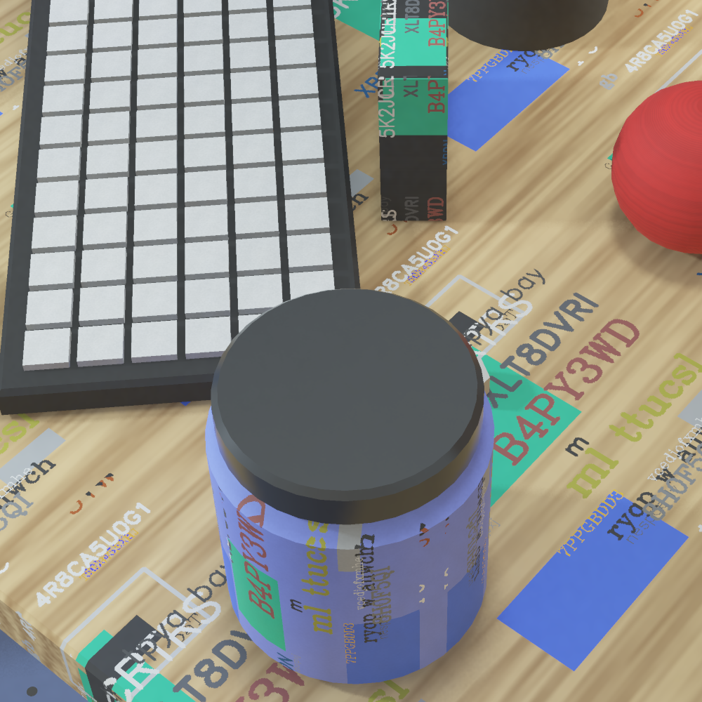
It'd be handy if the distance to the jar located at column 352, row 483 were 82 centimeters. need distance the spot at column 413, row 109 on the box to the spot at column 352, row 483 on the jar Taking depth into account, the spot at column 413, row 109 on the box and the spot at column 352, row 483 on the jar are 20.2 centimeters apart.
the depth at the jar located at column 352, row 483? The distance from the camera to the jar located at column 352, row 483 is 45.3 centimeters.
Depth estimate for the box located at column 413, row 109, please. Along the camera's viewing axis, the box located at column 413, row 109 is 61.2 centimeters out.
